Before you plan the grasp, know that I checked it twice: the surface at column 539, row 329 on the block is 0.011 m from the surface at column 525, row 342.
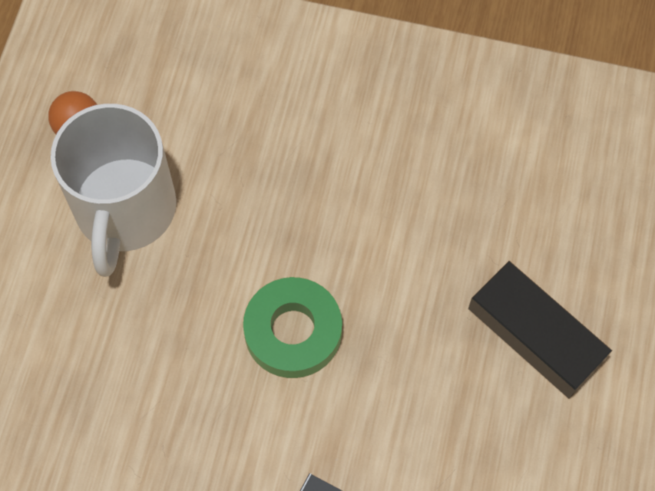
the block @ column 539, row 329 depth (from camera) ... 0.687 m
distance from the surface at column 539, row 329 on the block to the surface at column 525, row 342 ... 0.011 m
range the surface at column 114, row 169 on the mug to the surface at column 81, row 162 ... 0.026 m
